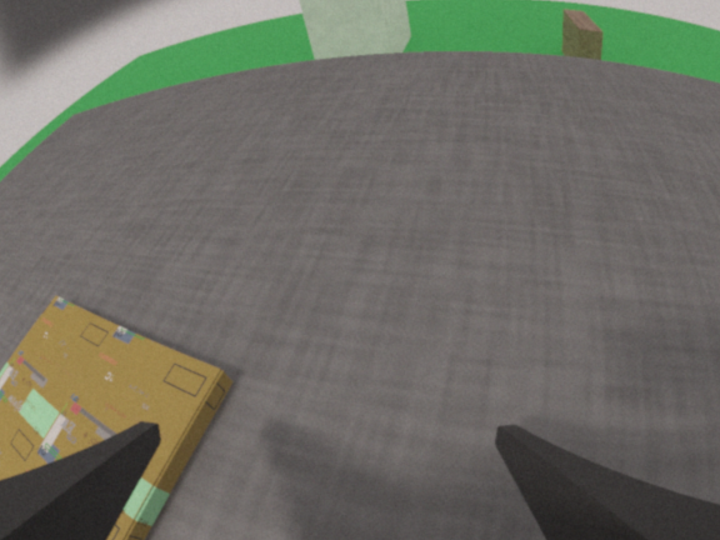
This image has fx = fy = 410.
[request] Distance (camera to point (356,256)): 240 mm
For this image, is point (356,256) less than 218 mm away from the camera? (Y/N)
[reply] N
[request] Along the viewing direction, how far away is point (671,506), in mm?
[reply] The camera is 61 mm from point (671,506).
